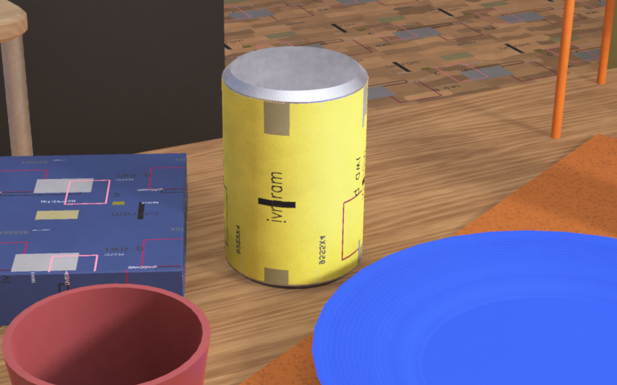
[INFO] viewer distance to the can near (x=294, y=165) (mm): 619
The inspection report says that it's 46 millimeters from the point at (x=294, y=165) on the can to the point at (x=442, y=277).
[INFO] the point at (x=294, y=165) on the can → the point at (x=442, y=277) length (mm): 46
